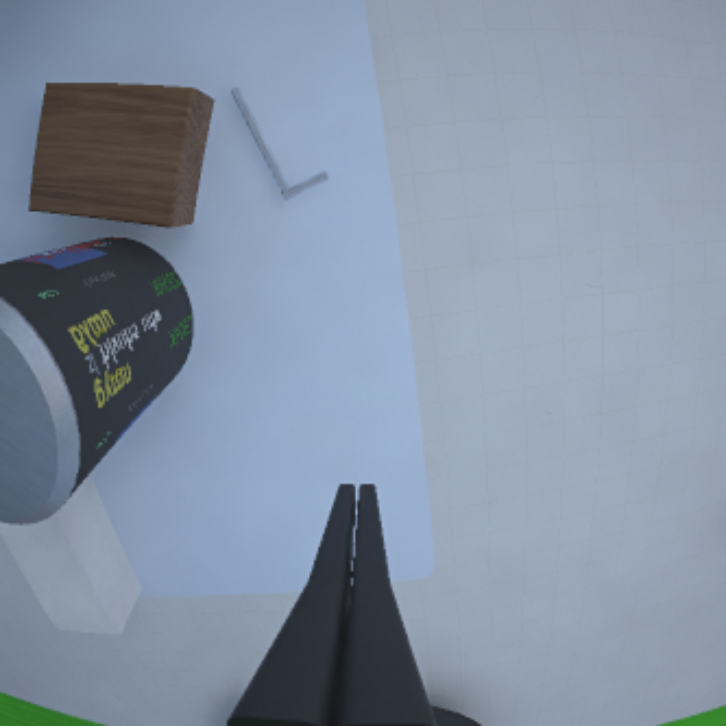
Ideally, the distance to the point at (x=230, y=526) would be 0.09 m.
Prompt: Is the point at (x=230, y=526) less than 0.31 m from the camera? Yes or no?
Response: yes

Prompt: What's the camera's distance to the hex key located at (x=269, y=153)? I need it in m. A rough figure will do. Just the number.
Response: 0.19

